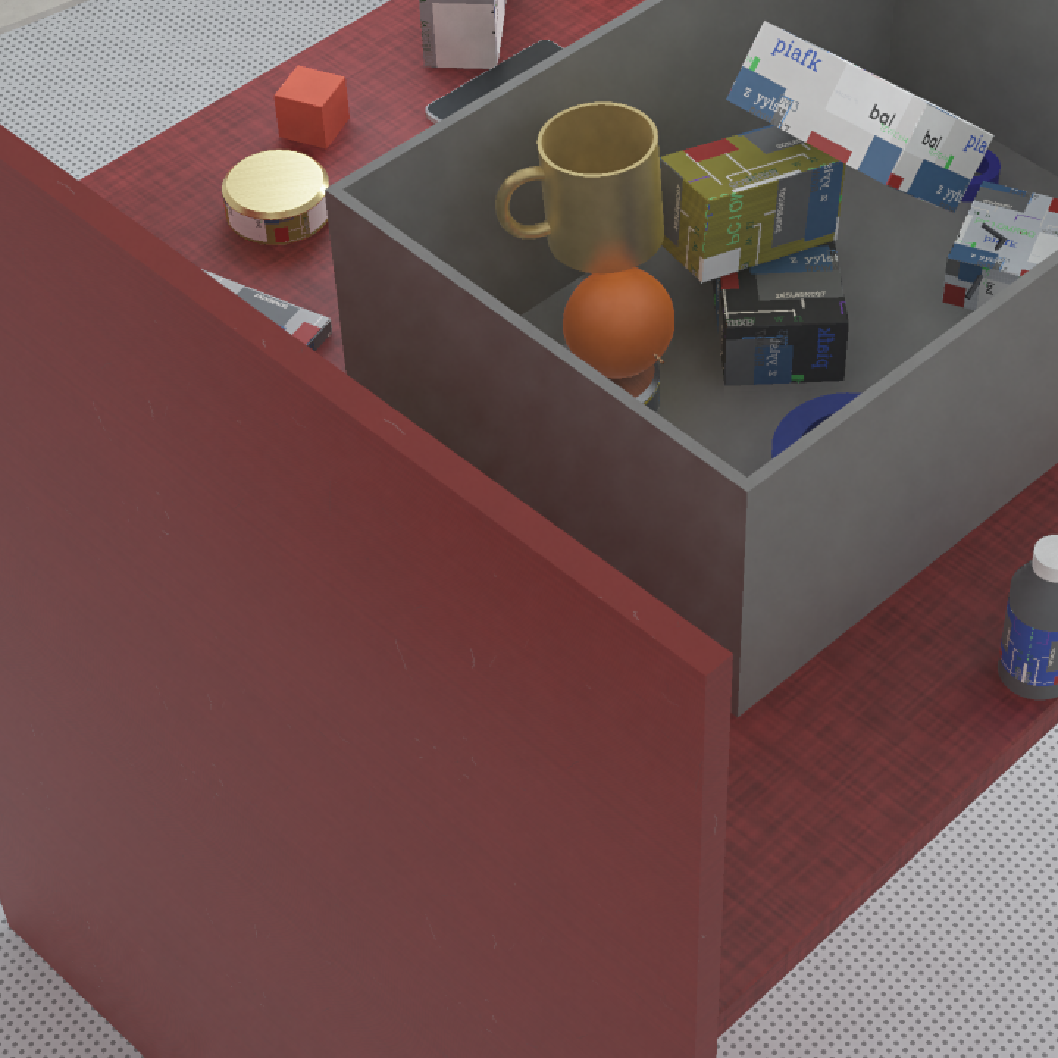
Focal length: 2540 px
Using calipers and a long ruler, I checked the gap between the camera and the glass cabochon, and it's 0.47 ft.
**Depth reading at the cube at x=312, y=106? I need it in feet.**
The cube at x=312, y=106 sits about 6.8 ft away.

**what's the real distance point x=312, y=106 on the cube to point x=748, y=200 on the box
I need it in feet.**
Approximately 1.4 ft.

